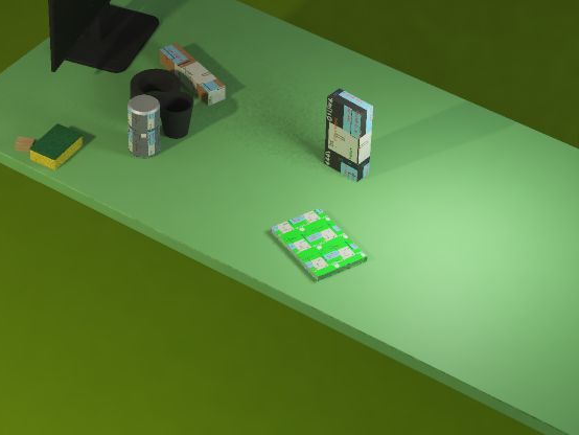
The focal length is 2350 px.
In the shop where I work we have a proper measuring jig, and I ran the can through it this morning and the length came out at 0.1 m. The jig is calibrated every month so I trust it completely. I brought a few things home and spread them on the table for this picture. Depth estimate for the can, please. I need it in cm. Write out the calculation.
Real size = 10.0 cm (given)
Opposite edges: (143, 95), (143, 157)
Apparent size = 157 - 95 = 62 px
Depth = focal length * real size / apparent size = 2350 * 10.0 / 62 = 379.0 cm
